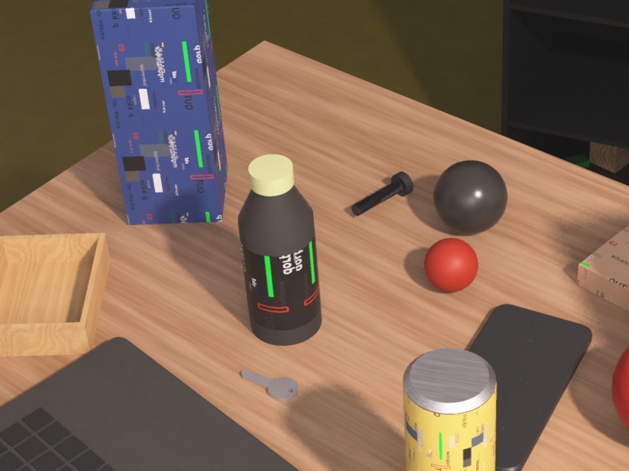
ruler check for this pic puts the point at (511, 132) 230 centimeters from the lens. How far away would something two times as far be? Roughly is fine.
It works out to 460 centimeters.
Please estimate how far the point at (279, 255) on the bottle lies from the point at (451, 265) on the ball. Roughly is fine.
13 centimeters
